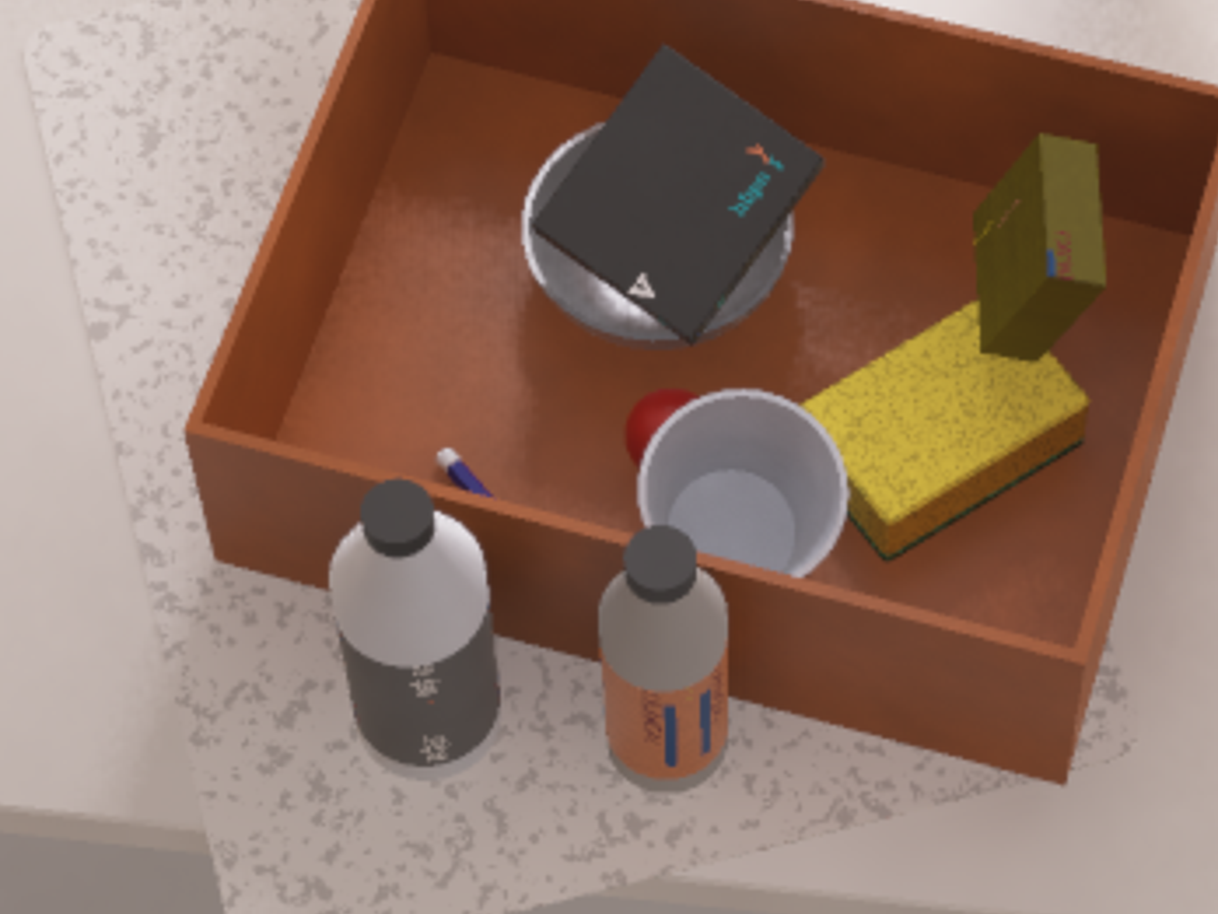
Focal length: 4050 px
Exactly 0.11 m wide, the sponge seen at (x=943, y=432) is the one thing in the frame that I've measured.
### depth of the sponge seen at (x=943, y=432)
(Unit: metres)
1.79

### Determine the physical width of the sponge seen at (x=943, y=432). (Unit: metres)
0.11

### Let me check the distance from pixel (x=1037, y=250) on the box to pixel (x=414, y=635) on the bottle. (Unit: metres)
0.33

